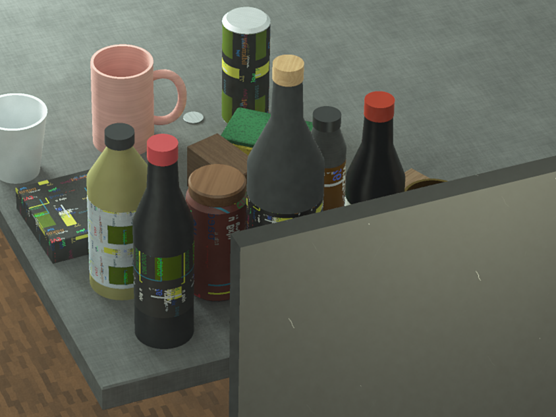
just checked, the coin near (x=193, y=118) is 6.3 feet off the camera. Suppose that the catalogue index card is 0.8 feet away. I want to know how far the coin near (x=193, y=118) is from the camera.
6.3 feet
